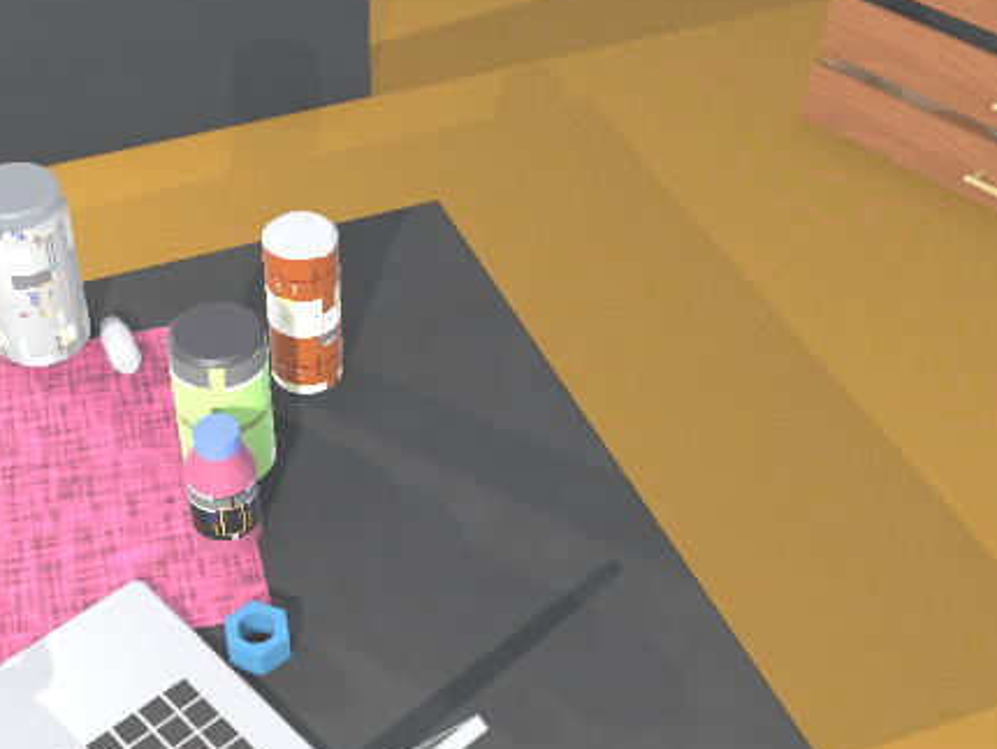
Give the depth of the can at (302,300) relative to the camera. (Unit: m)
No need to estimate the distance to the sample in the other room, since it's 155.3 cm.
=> Around 1.022 metres.
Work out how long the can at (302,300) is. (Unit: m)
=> Around 0.137 metres.
